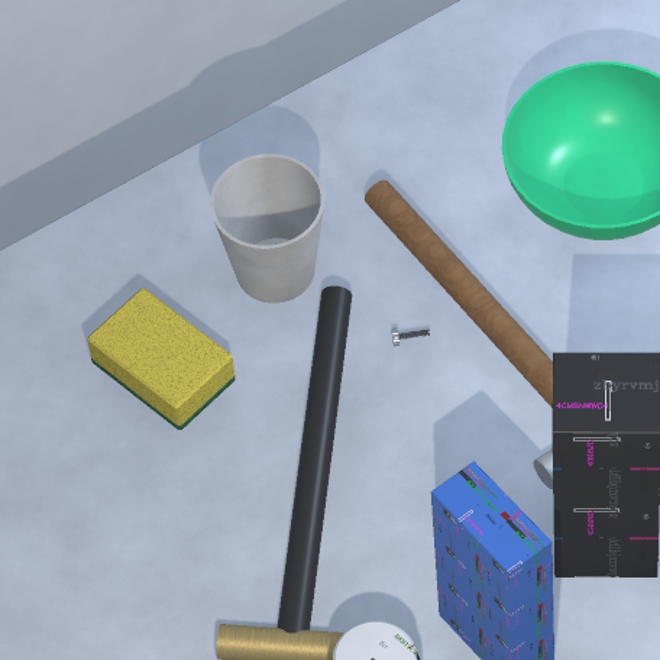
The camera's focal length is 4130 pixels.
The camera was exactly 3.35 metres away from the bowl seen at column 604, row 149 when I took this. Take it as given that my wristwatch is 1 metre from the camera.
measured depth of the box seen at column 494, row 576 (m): 2.97
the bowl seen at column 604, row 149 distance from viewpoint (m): 3.35
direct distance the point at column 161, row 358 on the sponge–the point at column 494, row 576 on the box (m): 0.39
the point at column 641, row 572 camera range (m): 3.13
